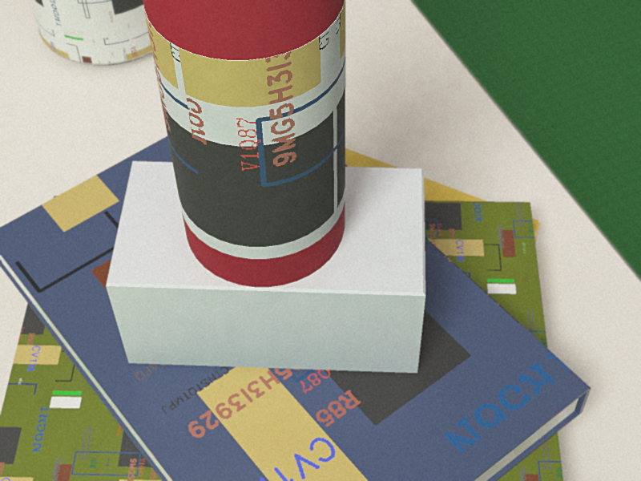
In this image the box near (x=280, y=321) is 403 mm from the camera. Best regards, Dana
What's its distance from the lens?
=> 403 mm.
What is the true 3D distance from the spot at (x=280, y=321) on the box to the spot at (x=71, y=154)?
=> Straight line: 220 mm.
